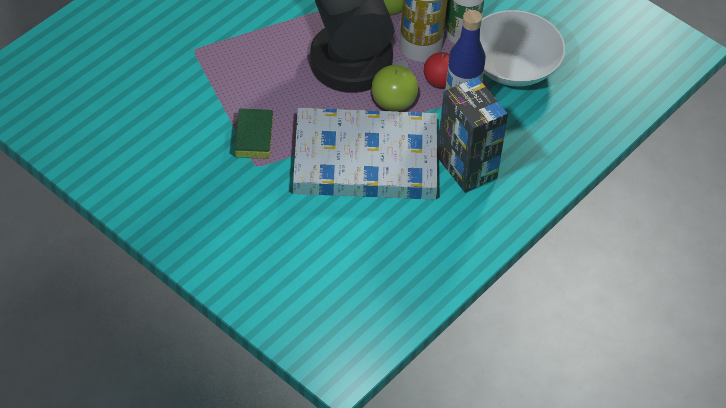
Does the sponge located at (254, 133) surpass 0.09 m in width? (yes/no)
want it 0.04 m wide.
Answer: No.
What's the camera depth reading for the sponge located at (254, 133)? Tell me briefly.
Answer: The sponge located at (254, 133) sits 2.66 m from the camera.
